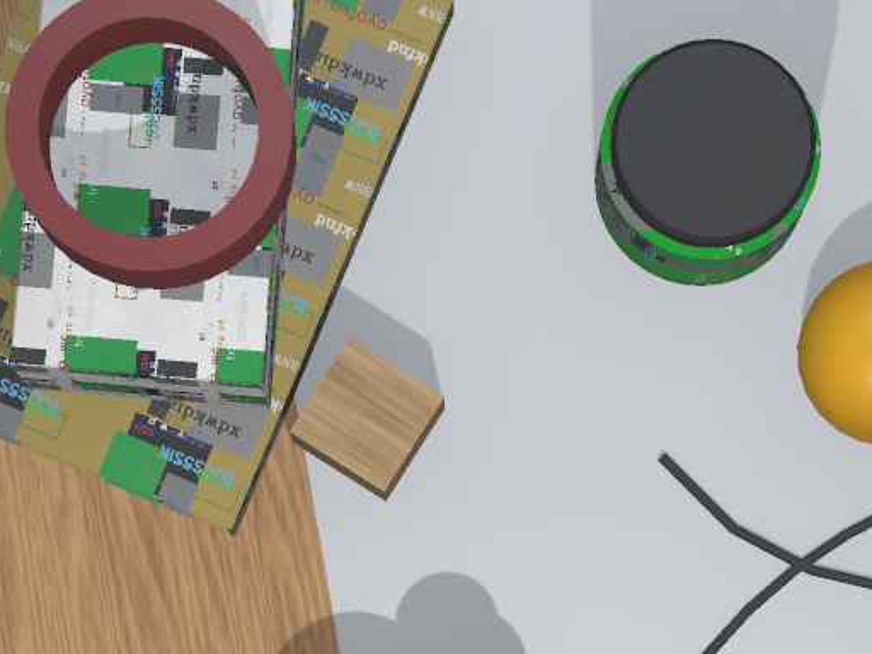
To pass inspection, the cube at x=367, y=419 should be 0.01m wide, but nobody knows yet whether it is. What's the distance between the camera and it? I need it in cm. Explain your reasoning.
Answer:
True size ≈ 4.4 cm
Edges: (317, 387), (418, 451)
Size in pixels = √((418 − 317)² + (451 − 387)²) = 120 px
Focal length ≈ 4750 px
Depth = focal length × true size ÷ size in pixels = 4750 × 4.4 ÷ 120 = 174.2 cm
